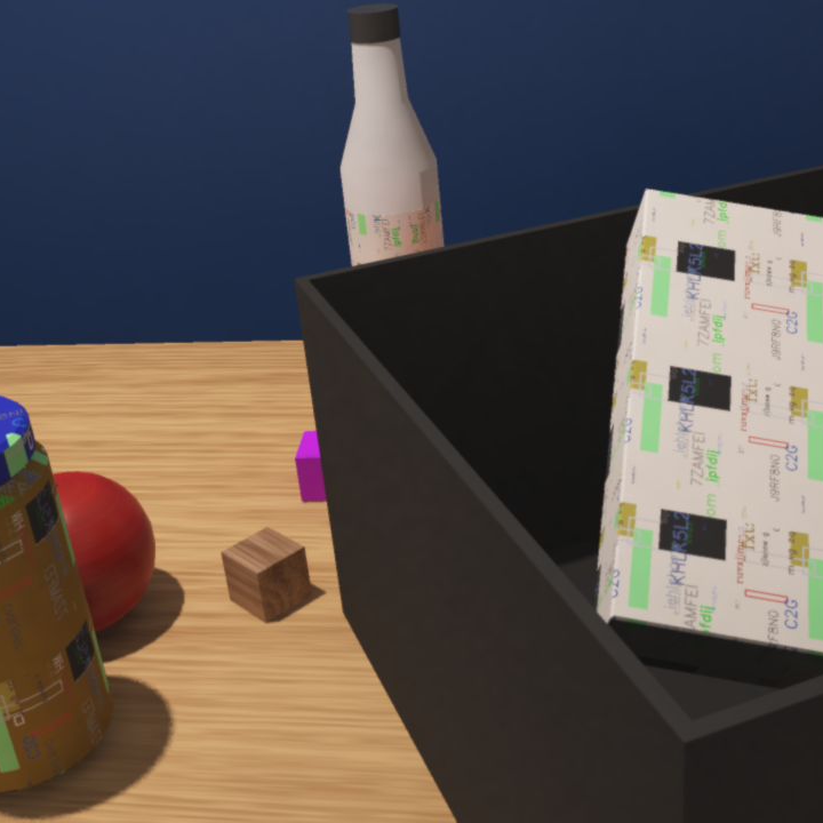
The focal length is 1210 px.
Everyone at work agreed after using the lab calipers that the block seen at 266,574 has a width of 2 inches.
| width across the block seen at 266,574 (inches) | 2 |
